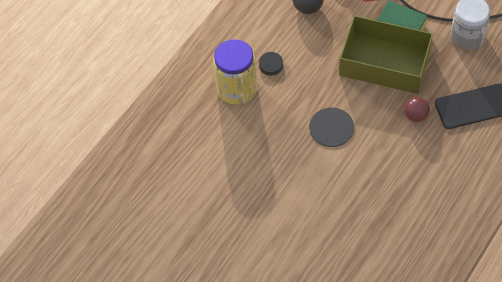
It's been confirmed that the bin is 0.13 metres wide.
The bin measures 0.13 metres across.
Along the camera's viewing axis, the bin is 1.77 metres out.
